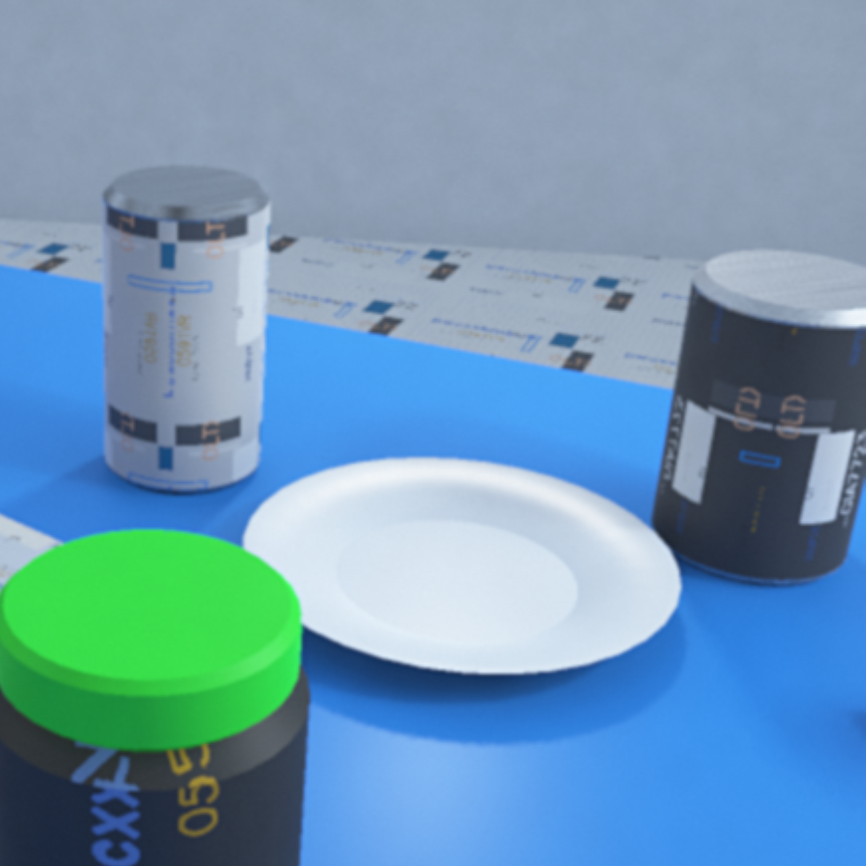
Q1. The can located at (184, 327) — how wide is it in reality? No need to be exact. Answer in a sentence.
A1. The can located at (184, 327) has a width of 0.06 metres.

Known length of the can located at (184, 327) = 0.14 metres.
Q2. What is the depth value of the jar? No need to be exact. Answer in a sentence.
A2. The jar has a depth from the camera of 0.28 metres.

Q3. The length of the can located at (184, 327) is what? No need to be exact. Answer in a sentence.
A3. Along its longest axis, the can located at (184, 327) measures 0.14 metres.

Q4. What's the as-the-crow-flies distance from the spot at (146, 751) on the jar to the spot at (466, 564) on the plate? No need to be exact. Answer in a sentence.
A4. Taking depth into account, the spot at (146, 751) on the jar and the spot at (466, 564) on the plate are 0.34 metres apart.

